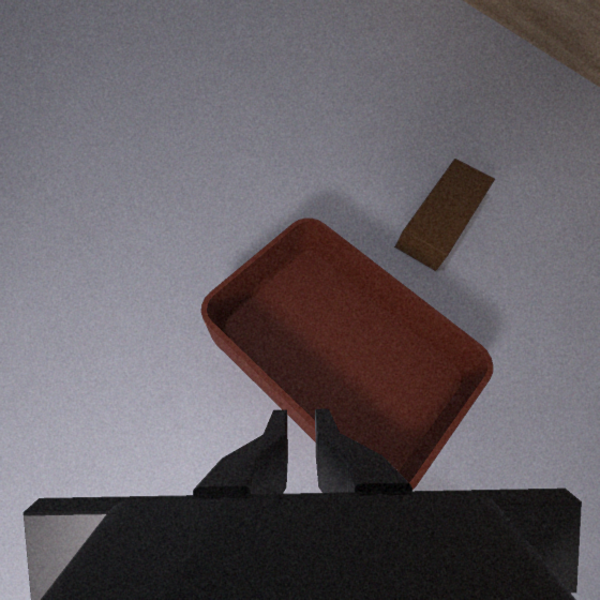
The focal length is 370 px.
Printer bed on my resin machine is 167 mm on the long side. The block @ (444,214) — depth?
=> 401 mm
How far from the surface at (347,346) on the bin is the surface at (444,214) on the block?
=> 180 mm
